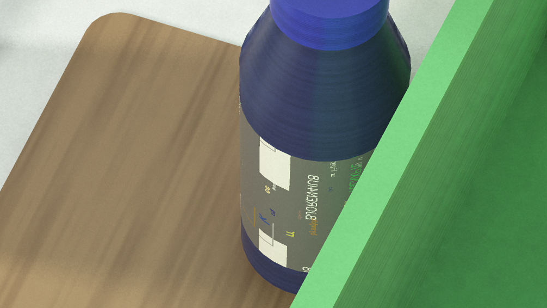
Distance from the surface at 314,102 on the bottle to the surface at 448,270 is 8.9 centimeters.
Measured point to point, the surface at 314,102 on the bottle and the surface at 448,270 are 8.9 centimeters apart.
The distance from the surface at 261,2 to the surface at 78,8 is 5.3 centimeters.
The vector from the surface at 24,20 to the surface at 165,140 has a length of 5.9 centimeters.
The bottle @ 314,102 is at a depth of 35.2 centimeters.
